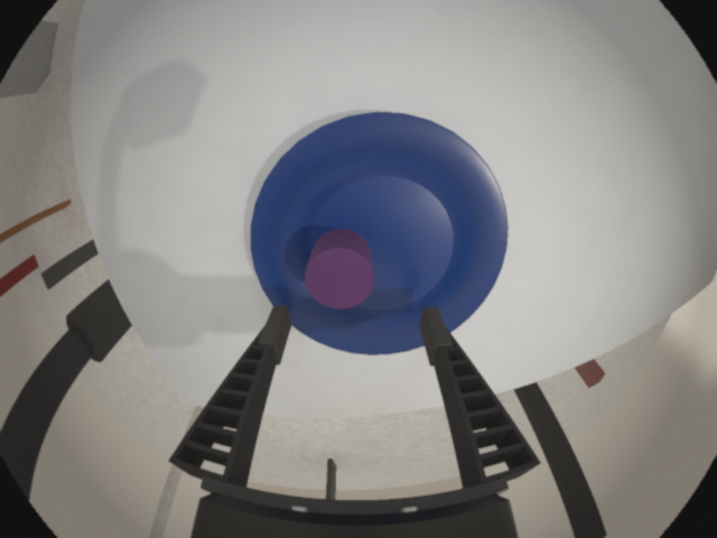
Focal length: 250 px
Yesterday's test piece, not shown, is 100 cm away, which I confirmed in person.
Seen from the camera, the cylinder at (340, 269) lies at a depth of 12.9 cm.
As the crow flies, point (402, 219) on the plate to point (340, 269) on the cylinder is 5.2 cm.
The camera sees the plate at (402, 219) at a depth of 15 cm.
